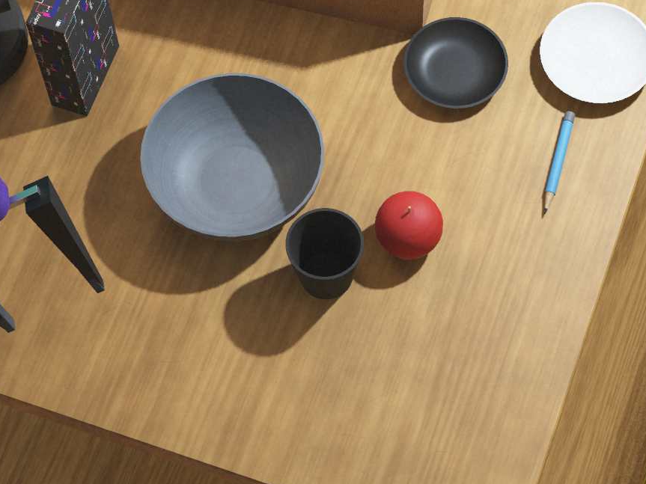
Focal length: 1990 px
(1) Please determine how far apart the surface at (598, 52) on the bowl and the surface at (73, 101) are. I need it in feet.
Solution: 1.8
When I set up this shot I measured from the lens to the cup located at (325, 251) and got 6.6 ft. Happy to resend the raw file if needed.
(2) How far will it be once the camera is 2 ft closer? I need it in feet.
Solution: 4.6
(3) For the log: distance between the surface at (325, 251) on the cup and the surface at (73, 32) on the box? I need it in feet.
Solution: 1.1
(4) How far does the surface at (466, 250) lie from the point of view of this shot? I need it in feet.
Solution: 6.6
